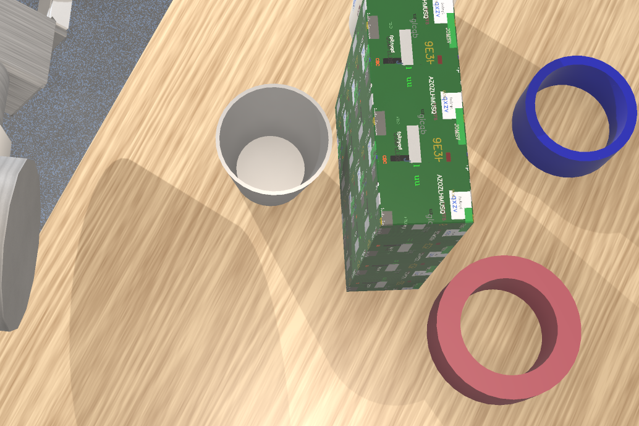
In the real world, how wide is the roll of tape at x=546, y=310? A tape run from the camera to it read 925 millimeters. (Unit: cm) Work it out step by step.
Distance ~ 92.5 cm (your figure)
Edges: (450, 385), (558, 278)
Span in pixels = sqrt((558 - 450)**2 + (385 - 278)**2) = 152 px
Focal length ~ 1170 px
Physical span = distance * span in pixels / focal length = 92.5 * 152 / 1170 = 12.0 cm
